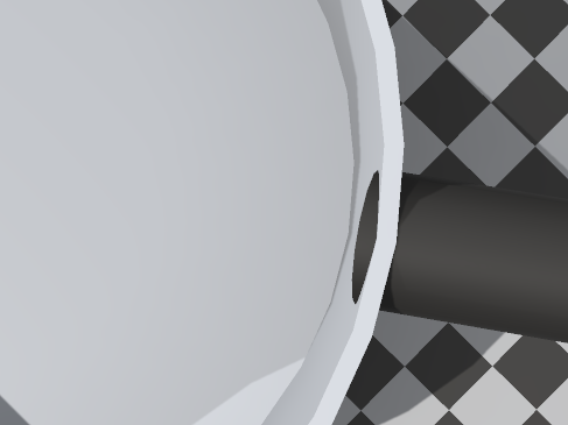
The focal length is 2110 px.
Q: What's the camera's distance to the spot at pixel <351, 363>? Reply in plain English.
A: Looks like 318 millimetres.
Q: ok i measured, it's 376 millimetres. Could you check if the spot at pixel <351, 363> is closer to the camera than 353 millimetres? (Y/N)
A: N
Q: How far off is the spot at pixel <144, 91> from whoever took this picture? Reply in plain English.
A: The camera is 484 millimetres from the spot at pixel <144, 91>.
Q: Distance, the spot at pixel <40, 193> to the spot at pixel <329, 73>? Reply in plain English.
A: It comes to 72 millimetres.
